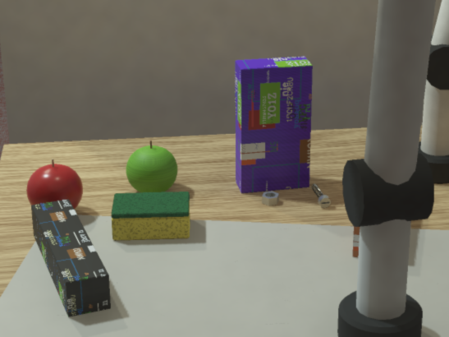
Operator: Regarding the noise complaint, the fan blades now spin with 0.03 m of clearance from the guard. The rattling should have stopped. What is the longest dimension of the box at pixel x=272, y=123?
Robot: It comes to about 0.17 m.
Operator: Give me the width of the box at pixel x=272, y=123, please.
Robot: Somewhere near 0.09 m.
